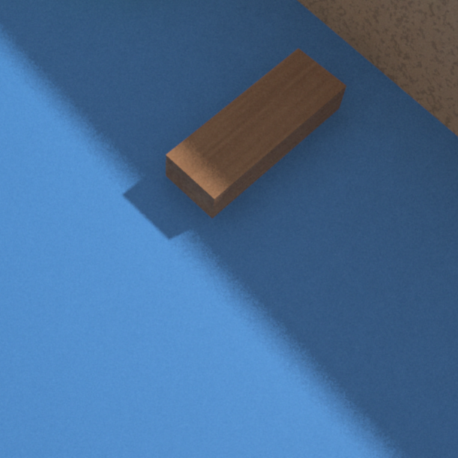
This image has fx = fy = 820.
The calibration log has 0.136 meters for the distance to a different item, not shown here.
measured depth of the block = 0.375 meters.
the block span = 0.091 meters.
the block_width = 0.035 meters.
